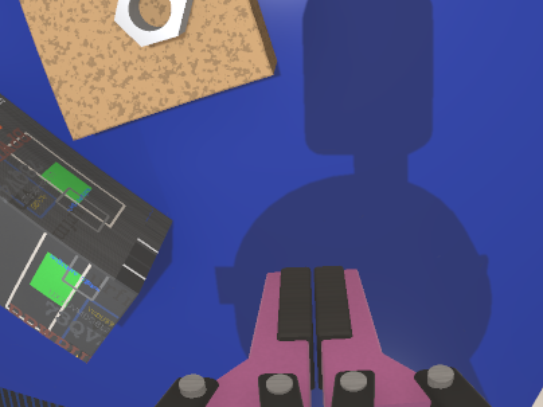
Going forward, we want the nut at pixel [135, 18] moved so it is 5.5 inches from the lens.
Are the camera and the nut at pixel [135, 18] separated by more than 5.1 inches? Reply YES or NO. YES.
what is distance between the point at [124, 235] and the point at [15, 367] 7 inches.
